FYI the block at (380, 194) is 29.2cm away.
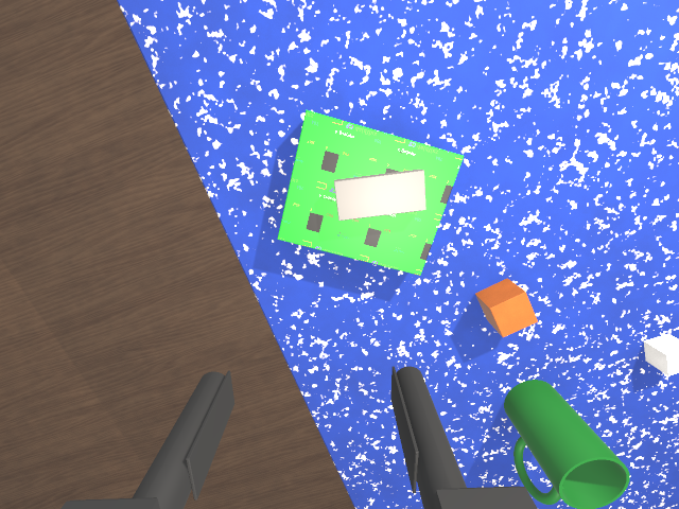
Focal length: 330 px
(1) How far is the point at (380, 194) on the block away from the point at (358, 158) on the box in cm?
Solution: Straight line: 4cm.
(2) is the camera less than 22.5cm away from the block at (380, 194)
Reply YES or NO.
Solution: NO
